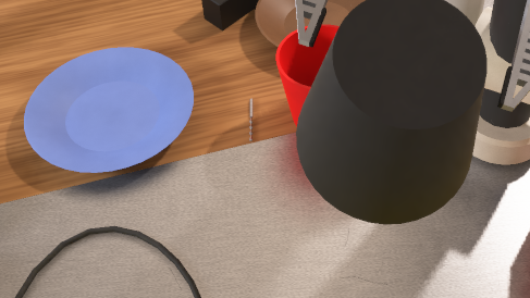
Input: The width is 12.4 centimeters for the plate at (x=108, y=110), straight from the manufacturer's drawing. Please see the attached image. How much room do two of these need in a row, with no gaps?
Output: 24.8 centimeters
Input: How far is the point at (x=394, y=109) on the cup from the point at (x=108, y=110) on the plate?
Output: Around 42 centimeters
